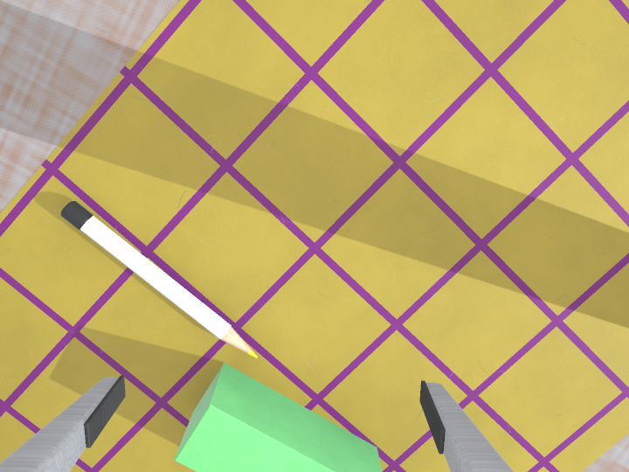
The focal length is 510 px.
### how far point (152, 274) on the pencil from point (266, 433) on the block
They're about 3.6 in apart.

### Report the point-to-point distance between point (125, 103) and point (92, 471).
Approximately 7.9 in.

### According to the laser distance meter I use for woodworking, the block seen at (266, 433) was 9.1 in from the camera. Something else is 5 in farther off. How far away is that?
Going by the figure you gave, it's 14.1 in.

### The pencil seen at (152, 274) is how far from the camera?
The depth is 9.7 in.

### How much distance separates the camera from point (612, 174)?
9.7 in.

